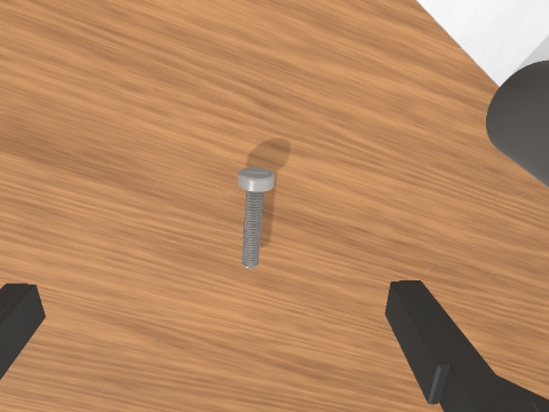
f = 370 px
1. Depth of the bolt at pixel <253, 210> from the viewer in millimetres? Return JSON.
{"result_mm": 199}
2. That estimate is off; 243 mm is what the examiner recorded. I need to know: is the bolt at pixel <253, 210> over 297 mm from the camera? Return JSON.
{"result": false}
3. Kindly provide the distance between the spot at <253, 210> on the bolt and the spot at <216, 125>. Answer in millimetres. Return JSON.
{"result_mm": 59}
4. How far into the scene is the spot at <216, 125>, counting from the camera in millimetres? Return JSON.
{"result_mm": 234}
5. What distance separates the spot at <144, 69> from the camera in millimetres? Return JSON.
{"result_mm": 217}
